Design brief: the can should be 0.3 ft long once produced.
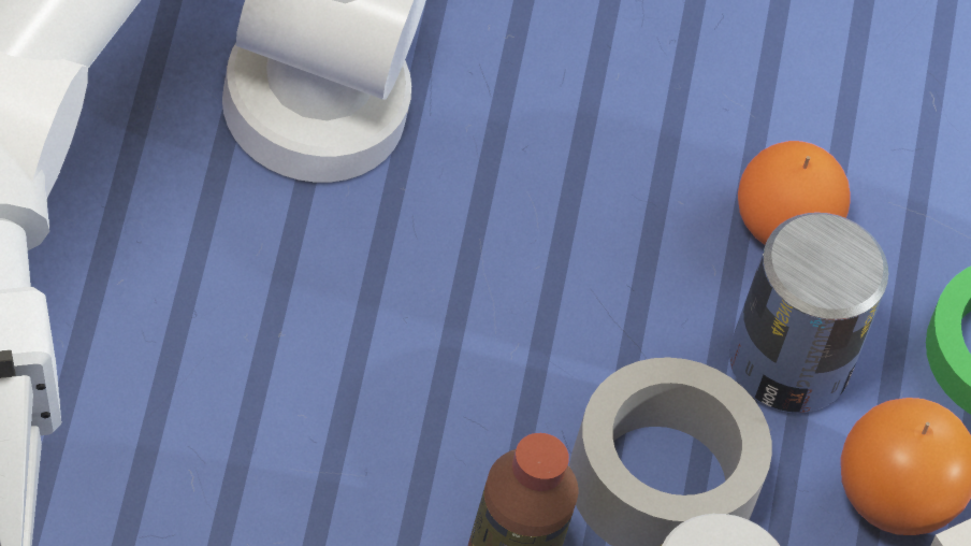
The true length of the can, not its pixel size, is 0.4 ft.
